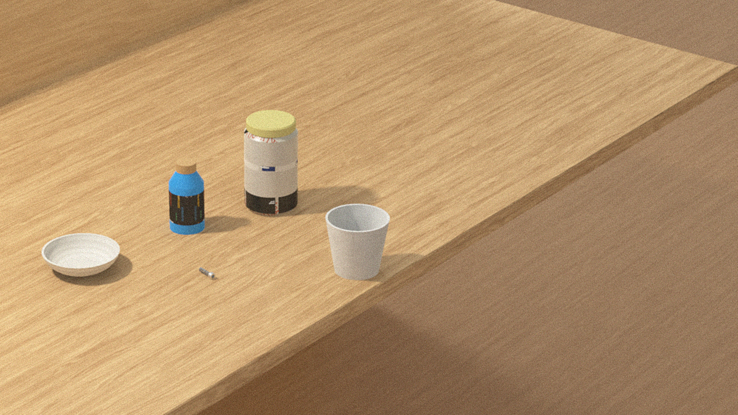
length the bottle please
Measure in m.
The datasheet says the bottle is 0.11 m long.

0.11 m

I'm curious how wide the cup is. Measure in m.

0.07 m

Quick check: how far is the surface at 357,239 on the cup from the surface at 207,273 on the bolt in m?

0.21 m

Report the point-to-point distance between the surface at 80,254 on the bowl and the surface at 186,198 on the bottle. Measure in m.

0.17 m

